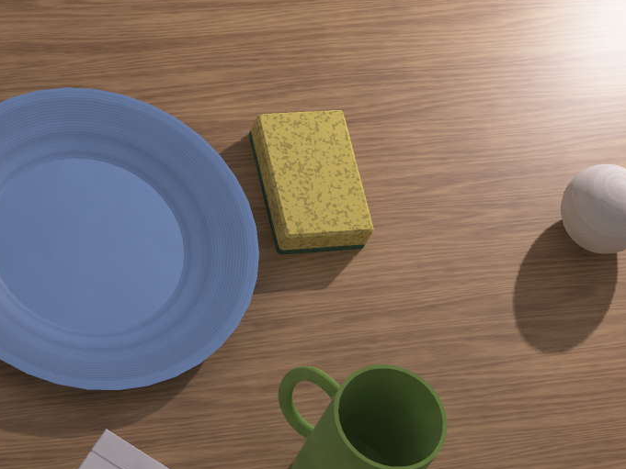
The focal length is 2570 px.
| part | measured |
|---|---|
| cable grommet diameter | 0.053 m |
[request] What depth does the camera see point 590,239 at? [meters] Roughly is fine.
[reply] 1.9
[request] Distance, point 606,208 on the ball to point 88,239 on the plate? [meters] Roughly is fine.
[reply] 0.4
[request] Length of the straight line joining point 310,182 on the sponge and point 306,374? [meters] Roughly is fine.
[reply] 0.2
